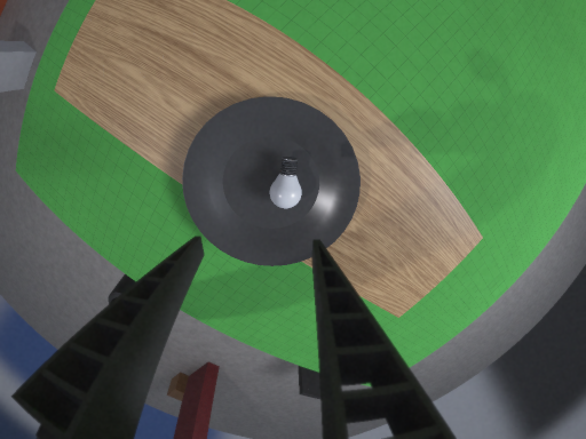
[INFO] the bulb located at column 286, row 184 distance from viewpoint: 0.237 meters
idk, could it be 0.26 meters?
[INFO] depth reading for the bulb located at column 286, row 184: 0.237 meters
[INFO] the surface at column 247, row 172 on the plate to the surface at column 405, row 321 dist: 0.382 meters
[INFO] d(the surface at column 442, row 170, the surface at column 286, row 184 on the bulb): 0.203 meters
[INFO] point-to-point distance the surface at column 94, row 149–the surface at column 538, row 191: 0.722 meters
